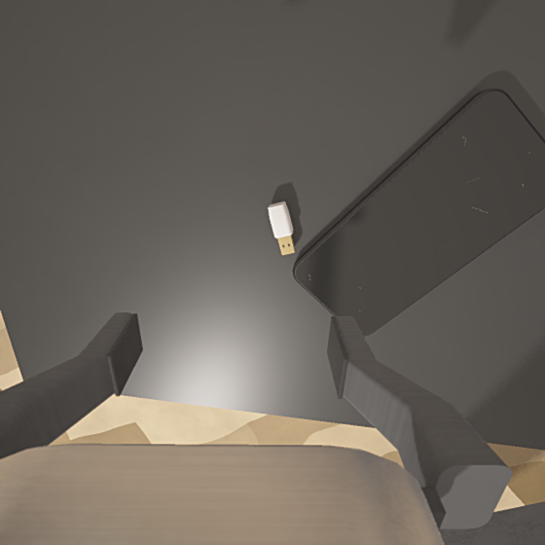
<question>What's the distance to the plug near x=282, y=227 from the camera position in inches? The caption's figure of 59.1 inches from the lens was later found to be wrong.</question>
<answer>8.1 inches</answer>
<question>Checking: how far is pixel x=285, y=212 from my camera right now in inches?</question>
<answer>8 inches</answer>
